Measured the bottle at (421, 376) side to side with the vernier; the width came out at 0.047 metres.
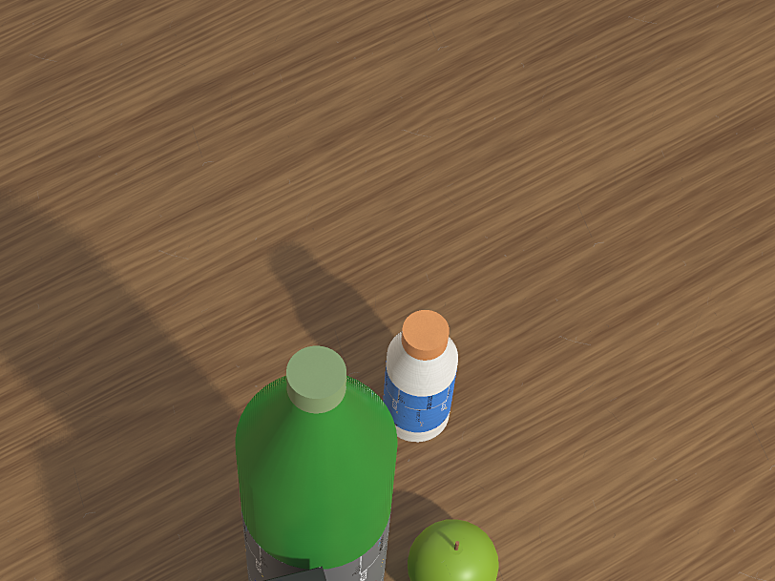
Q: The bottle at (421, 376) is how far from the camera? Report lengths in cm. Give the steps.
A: Real size = 4.7 cm (as stated)
Edge pixels: (386, 372), (454, 379)
Size in pixels = √((454 − 386)² + (379 − 372)²) = 68 px
Focal length ≈ 1630 px
Depth = focal length × real size ÷ size in pixels = 1630 × 4.7 ÷ 68 = 112.7 cm
